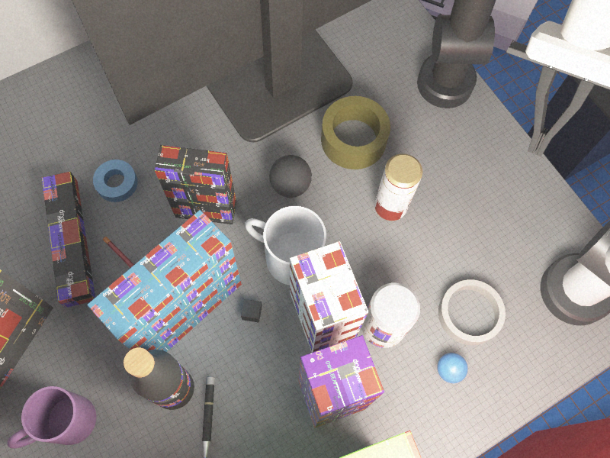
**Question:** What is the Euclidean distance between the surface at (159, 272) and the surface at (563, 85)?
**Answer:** About 55.6 in apart.

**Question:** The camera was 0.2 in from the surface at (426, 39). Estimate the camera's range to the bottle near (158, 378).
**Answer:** The depth is 29.7 in.

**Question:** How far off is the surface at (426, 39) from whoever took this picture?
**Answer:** 0.2 in can't be right. It looks like about 45.2 in.

